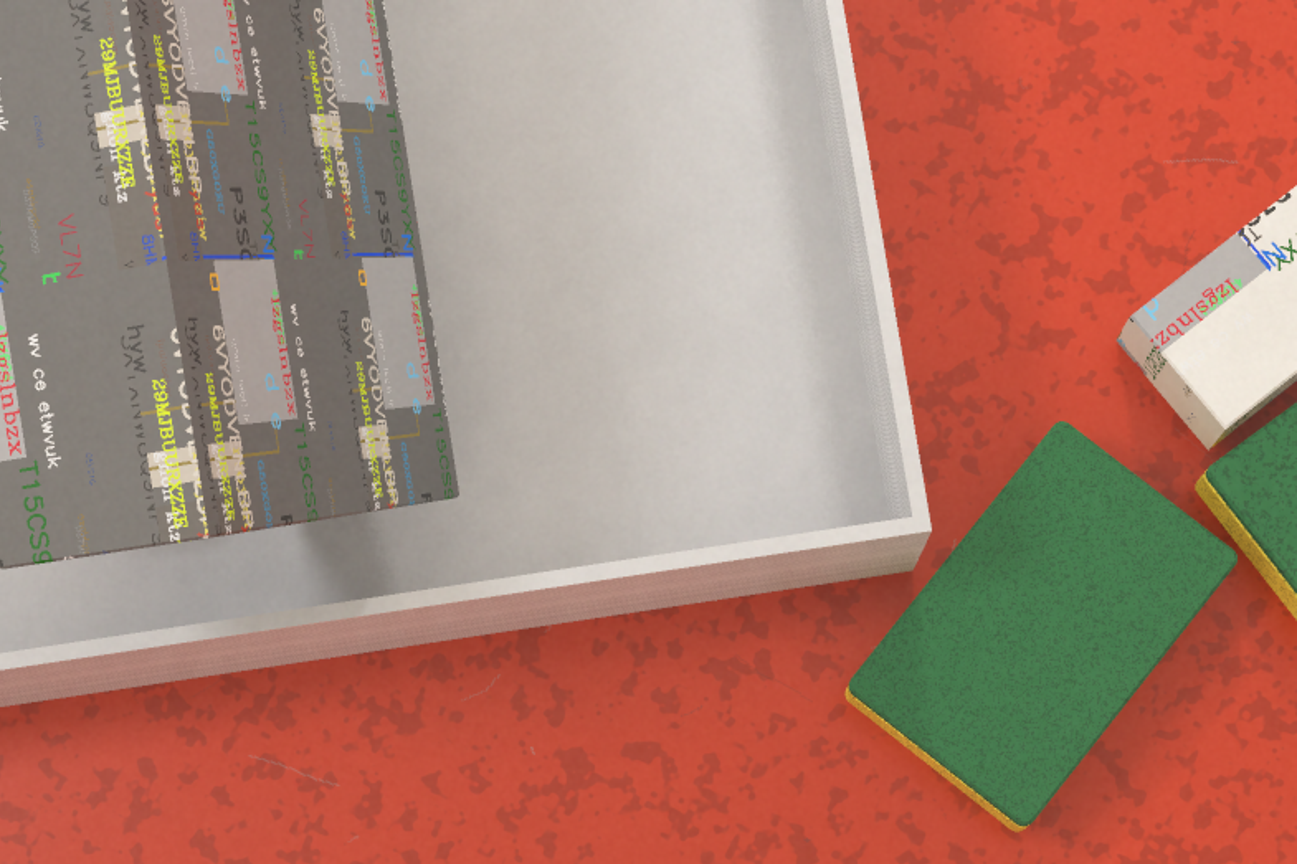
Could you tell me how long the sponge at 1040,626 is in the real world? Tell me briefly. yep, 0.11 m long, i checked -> No need to estimate: it's 0.11 m.
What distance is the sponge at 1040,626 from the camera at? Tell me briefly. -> It's 1.134 m away.
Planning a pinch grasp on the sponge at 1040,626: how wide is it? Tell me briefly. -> 0.07 m
